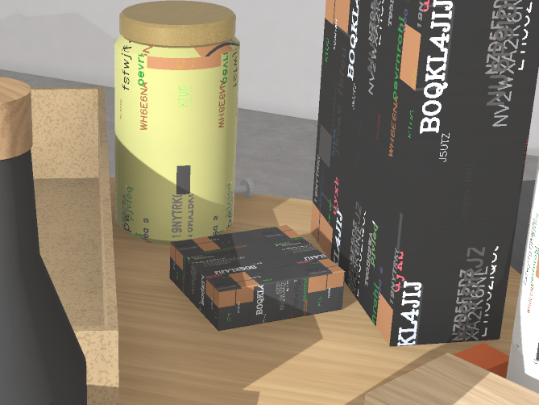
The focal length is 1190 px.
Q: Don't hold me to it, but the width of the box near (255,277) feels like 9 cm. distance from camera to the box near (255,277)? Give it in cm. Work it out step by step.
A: Physical span ≈ 9.9 cm
Edge pixels: (179, 288), (337, 265)
Span in the image = √((337 − 179)² + (288 − 265)²) = 160 px
Distance = focal length × physical span ÷ span in the image = 1190 × 9.9 ÷ 160 = 73.6 cm
